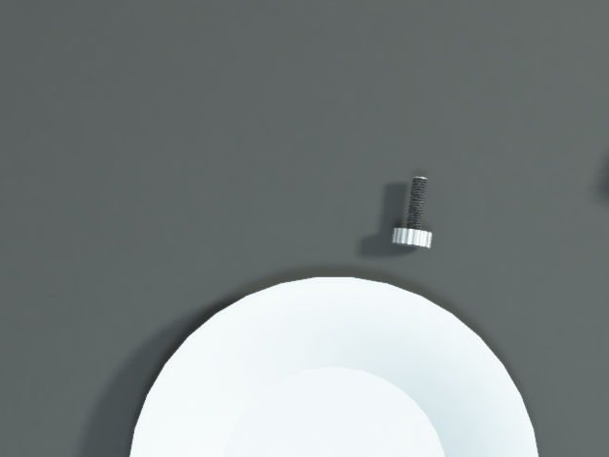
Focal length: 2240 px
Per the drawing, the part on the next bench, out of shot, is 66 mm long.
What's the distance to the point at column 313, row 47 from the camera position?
841 mm.
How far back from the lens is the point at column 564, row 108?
839 mm.
